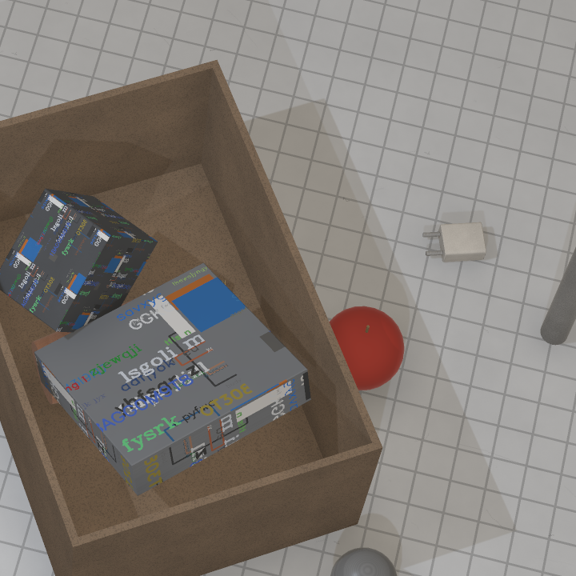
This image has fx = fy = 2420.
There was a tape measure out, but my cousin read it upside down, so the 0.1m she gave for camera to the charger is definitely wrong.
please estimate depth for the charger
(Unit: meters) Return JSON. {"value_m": 2.18}
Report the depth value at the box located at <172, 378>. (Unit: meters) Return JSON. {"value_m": 1.96}
